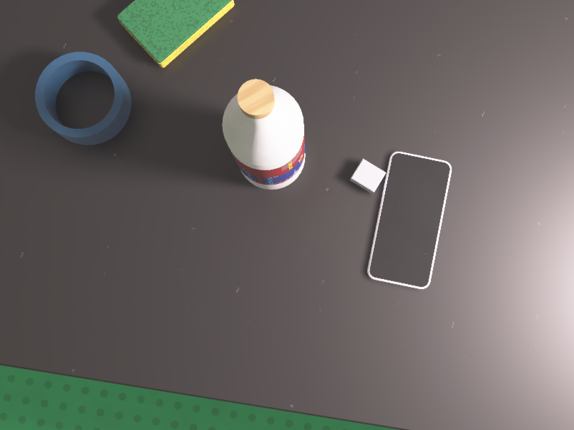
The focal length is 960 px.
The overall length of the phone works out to 14.6 centimetres.
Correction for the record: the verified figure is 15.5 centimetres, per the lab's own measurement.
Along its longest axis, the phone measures 15.5 centimetres.
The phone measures 7.4 centimetres across.
